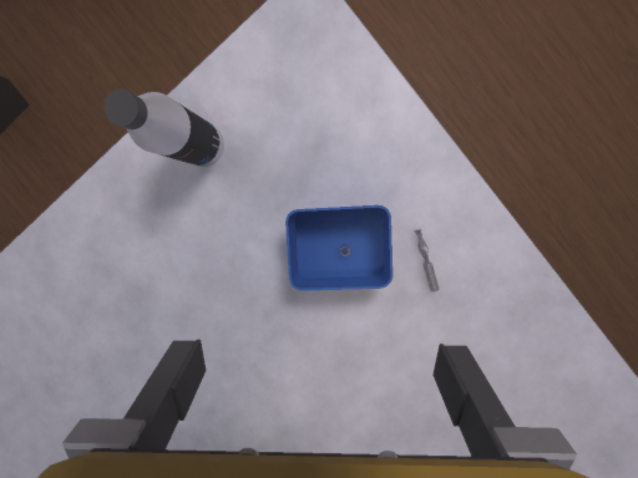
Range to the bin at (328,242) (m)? 0.405 metres
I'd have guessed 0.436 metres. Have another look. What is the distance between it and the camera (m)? 0.405 metres
